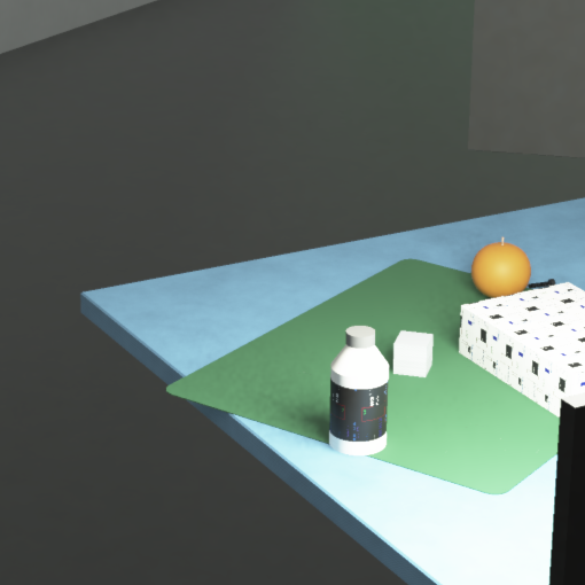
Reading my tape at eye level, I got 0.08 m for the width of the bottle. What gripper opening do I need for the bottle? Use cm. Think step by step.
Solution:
True size = 8.0 cm (your figure)
Answer: 8.0 cm
